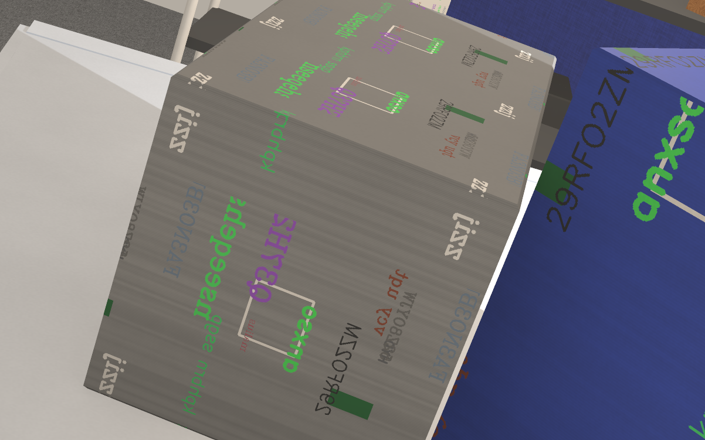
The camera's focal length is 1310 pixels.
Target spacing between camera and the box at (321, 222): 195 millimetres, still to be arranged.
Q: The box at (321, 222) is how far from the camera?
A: 245 millimetres
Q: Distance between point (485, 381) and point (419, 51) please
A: 82 millimetres
